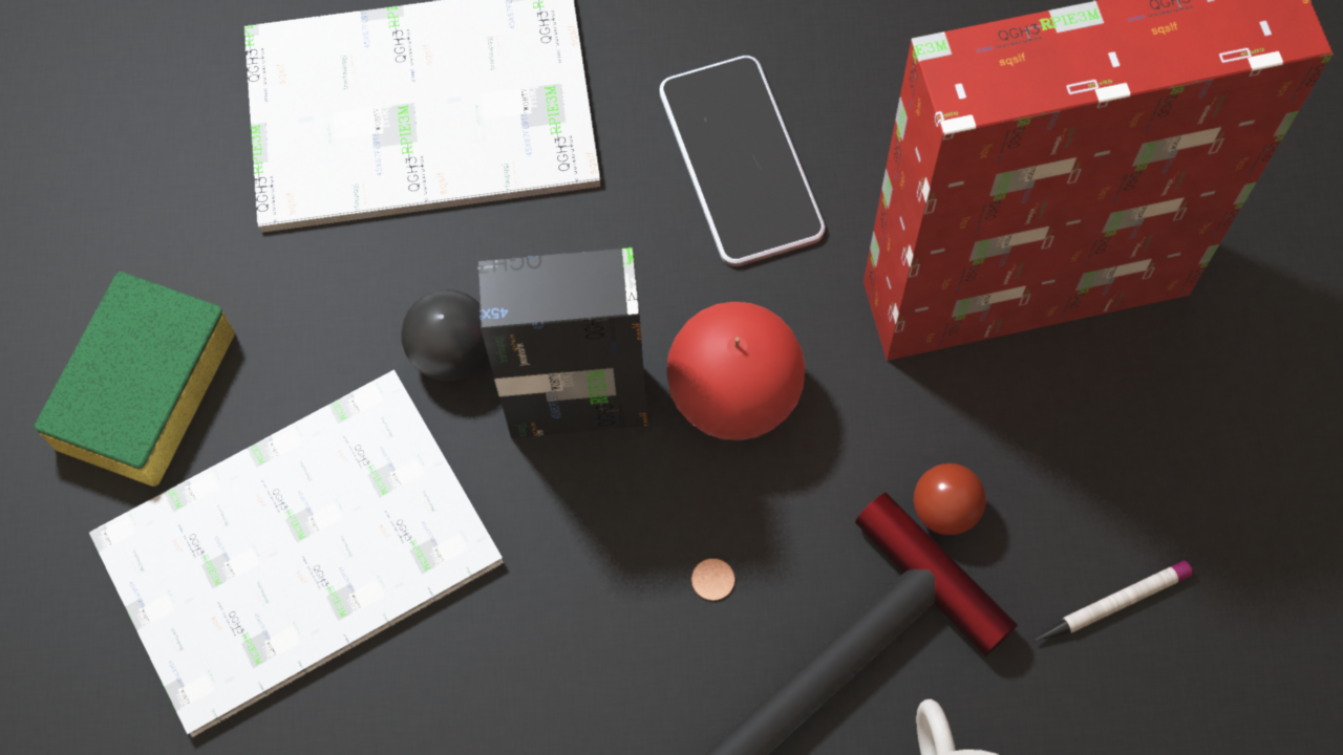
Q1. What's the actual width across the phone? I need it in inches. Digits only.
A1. 2.8

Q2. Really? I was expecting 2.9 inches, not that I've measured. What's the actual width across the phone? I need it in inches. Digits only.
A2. 2.8

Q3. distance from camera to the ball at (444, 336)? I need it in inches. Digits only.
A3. 43.6

